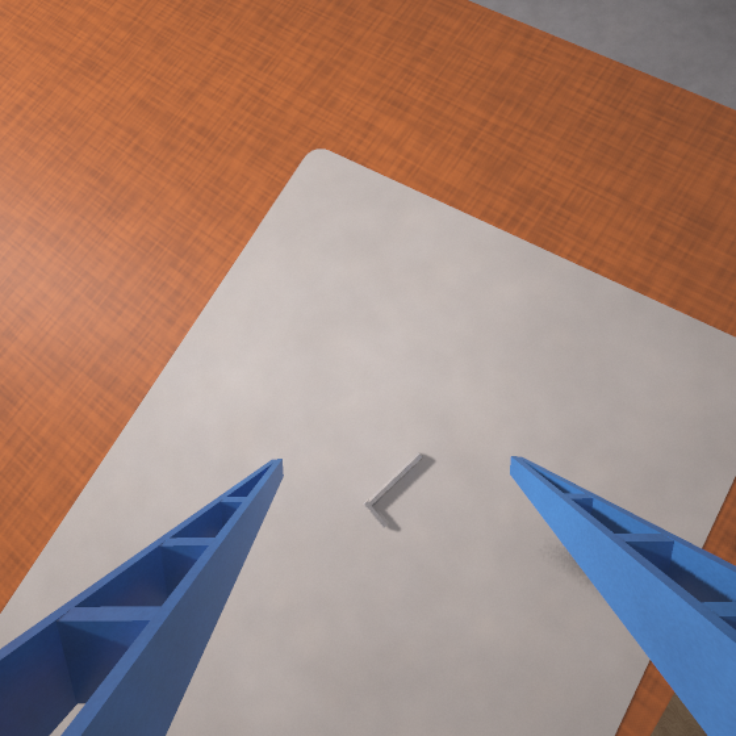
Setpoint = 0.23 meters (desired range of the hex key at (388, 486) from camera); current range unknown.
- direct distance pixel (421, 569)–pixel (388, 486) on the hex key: 0.05 meters
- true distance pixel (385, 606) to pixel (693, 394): 0.21 meters
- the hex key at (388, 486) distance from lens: 0.17 meters
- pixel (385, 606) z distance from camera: 0.16 meters
